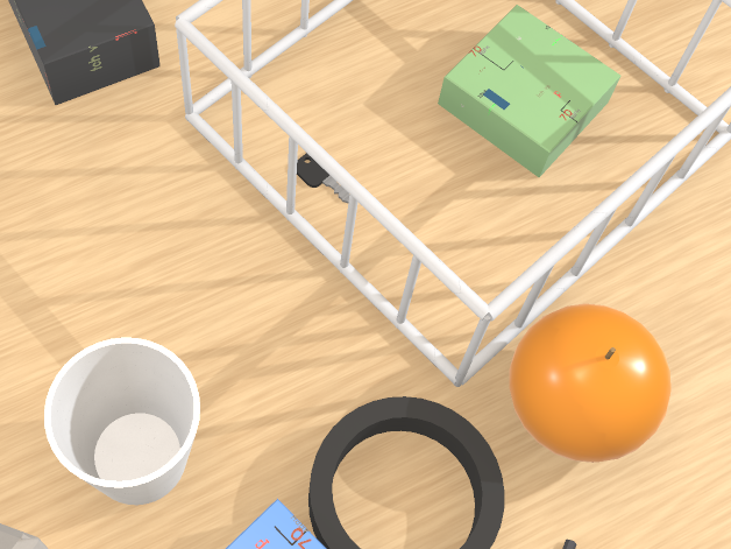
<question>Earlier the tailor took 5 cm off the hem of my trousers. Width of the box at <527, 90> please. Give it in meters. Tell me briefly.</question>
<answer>Somewhere near 0.081 m.</answer>
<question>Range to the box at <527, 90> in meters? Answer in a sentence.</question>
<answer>I'd say 0.699 m.</answer>
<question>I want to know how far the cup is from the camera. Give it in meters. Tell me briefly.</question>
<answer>Estimated at 0.632 m.</answer>
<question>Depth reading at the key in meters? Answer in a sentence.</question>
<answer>The depth is 0.702 m.</answer>
